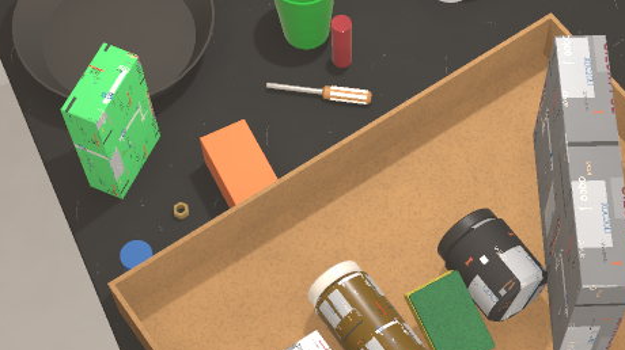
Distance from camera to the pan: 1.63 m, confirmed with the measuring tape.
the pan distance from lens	1.63 m
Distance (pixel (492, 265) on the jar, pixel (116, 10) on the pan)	0.59 m
